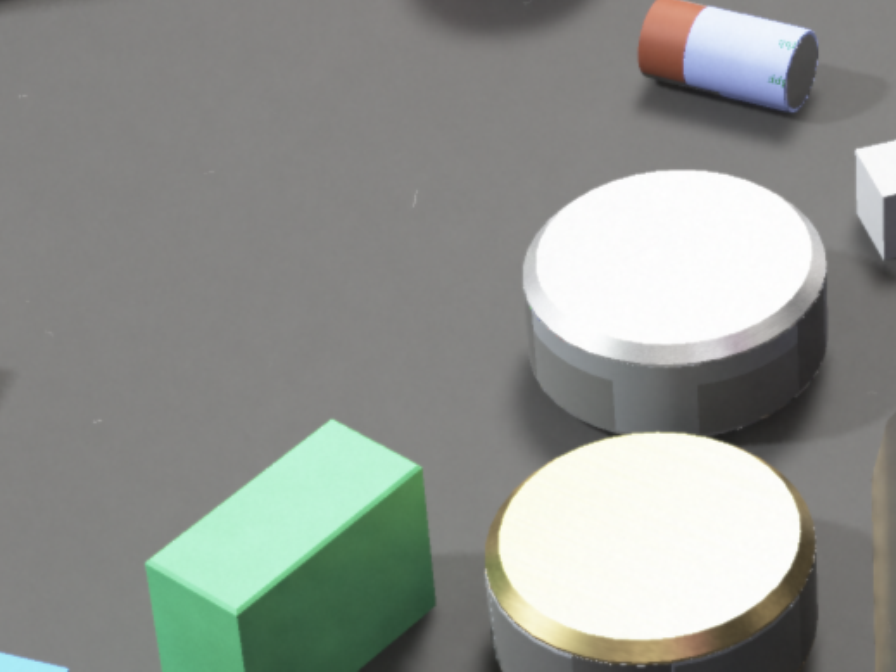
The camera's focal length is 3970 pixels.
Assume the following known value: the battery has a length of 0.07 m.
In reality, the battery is 0.03 m wide.
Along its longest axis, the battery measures 0.07 m.
